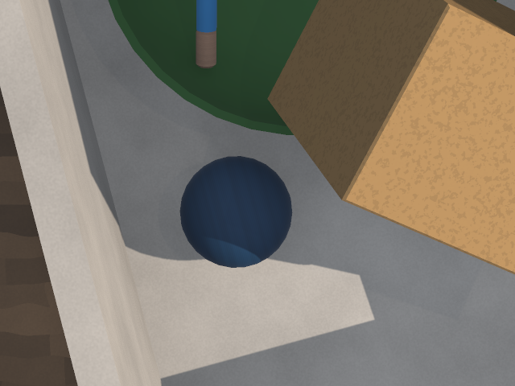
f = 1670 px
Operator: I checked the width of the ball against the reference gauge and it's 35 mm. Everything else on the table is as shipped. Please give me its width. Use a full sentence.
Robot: The physical width of the ball comes out to 35 mm.
